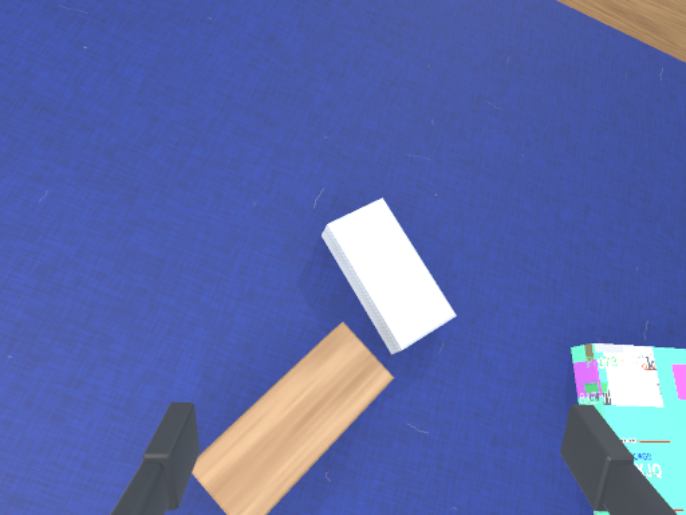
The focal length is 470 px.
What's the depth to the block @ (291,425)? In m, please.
0.227
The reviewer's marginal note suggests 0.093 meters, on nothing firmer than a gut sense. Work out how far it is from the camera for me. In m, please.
0.227
